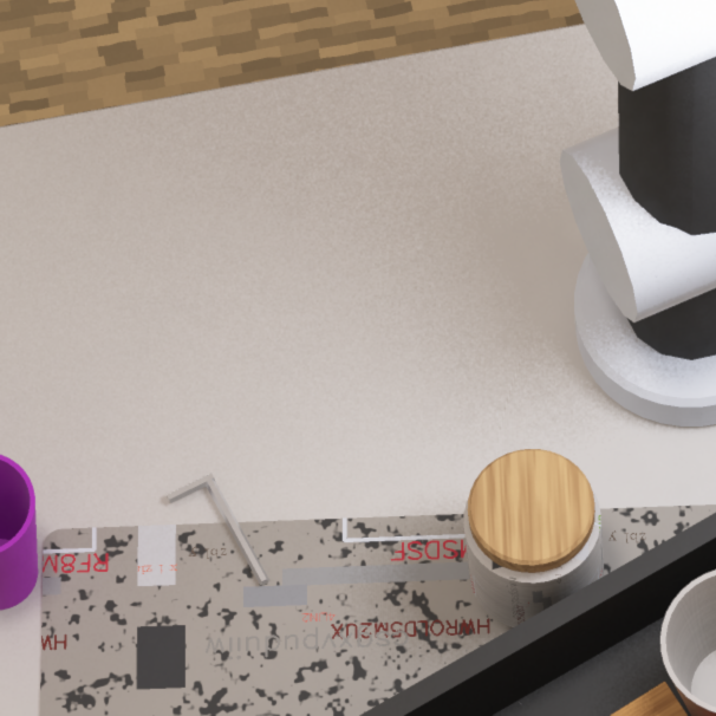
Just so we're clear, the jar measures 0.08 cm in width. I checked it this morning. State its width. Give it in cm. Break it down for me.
0.08 cm can't be right, so I'll go by the picture.
Distance from the camera ≈ 301.1 cm
Opposite edges: (468, 564), (594, 492)
Size in pixels = √((594 − 468)² + (564 − 492)²) = 145 px
Focal length ≈ 5310 px
Actual size = distance from the camera × size in pixels / focal length = 301.1 × 145 / 5310 = 8.2 cm
